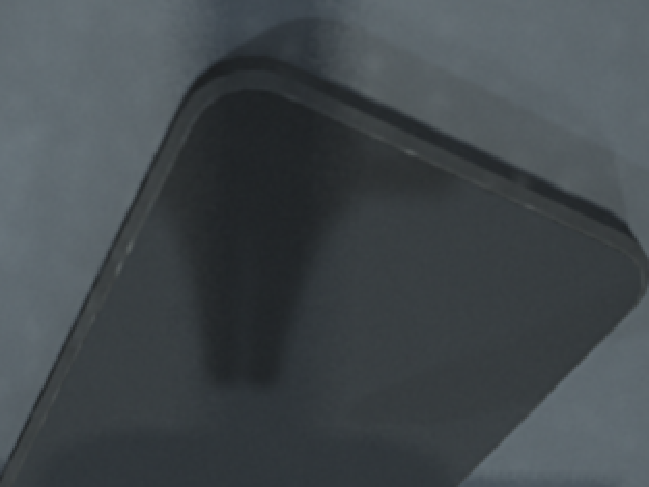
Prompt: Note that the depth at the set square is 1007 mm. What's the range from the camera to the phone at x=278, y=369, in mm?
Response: 128 millimetres

